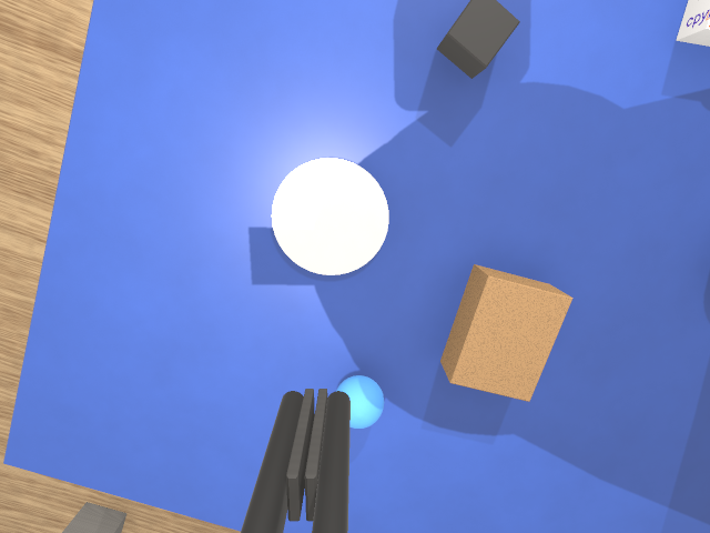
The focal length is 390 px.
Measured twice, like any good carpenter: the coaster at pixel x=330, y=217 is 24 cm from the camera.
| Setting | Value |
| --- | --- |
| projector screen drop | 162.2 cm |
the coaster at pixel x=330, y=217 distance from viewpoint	24 cm
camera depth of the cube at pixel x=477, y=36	19.5 cm
